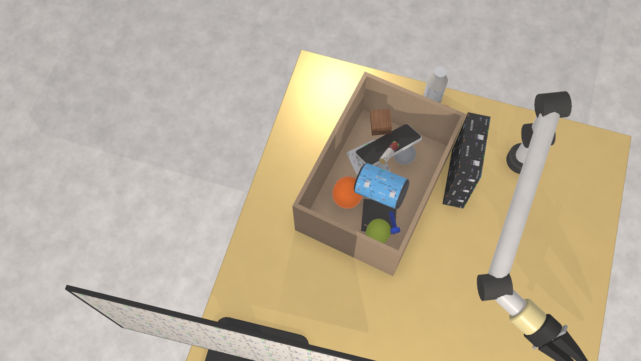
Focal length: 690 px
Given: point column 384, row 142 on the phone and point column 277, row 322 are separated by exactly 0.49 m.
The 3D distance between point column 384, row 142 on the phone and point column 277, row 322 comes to 0.49 m.
